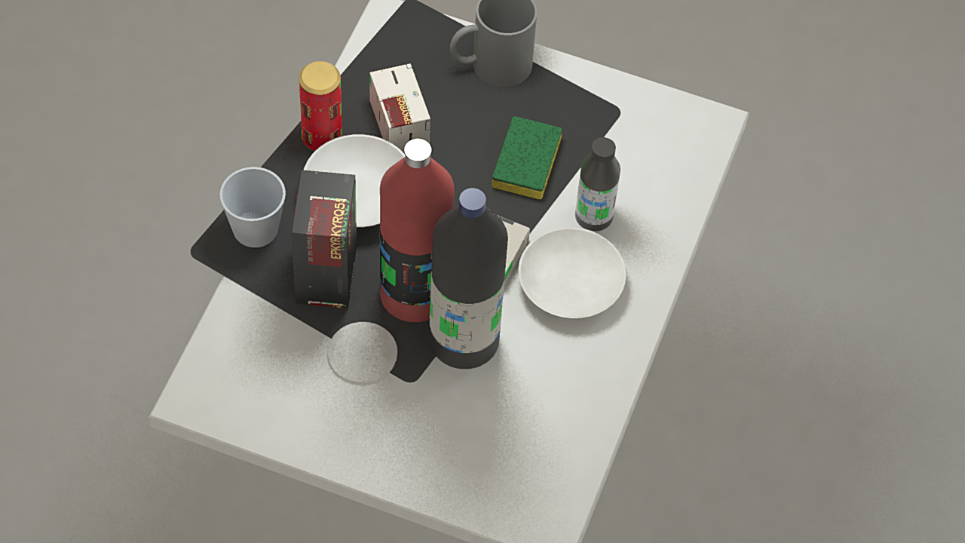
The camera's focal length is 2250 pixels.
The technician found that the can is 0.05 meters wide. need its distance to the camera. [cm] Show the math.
Actual span: about 5.0 cm (your figure)
Edge pixels: (300, 106), (340, 104)
Span in pixels = sqrt((340 - 300)^2 + (106 - 104)^2) = 40 px
Depth = focal length * actual span / span in pixels = 2250 * 5.0 / 40 = 281.2 cm
